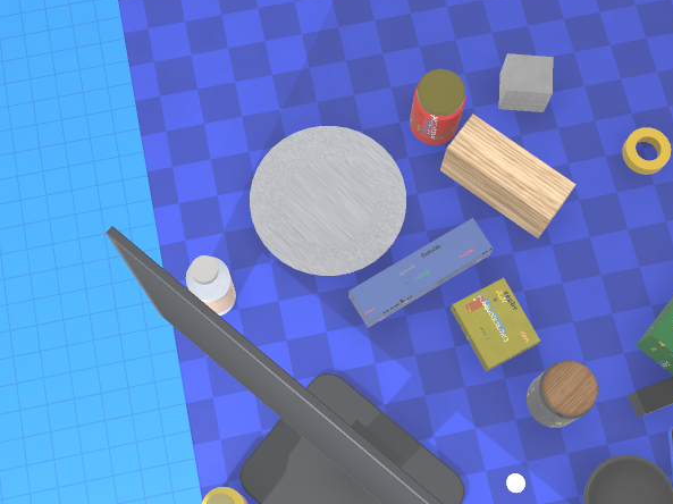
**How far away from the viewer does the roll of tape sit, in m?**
1.46 m

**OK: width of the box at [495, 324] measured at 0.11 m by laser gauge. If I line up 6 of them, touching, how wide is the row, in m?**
0.66 m

